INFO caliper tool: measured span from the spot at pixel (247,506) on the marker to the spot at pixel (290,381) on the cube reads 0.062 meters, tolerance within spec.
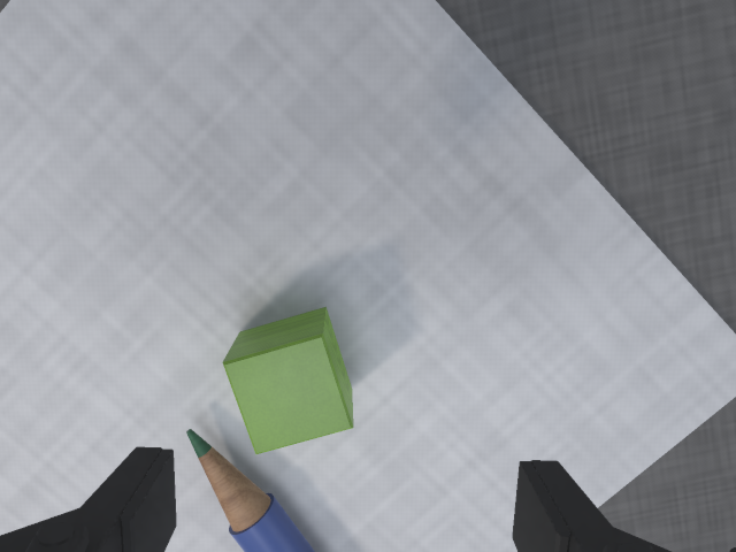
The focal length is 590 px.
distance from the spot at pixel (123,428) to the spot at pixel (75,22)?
Straight line: 0.15 meters.
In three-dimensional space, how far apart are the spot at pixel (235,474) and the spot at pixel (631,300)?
Straight line: 0.162 meters.
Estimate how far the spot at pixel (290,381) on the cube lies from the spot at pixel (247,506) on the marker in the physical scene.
Straight line: 0.062 meters.
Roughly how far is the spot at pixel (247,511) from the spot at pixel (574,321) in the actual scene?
Straight line: 0.141 meters.
